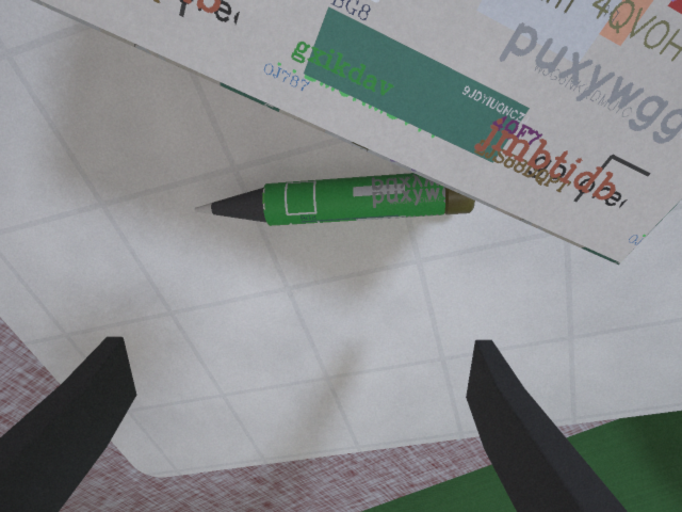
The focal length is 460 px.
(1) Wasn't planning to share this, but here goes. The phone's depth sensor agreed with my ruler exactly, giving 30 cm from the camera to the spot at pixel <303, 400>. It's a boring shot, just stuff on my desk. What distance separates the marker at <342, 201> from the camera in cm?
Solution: The camera is 19.9 centimeters from the marker at <342, 201>.
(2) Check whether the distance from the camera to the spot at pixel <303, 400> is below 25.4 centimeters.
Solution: no
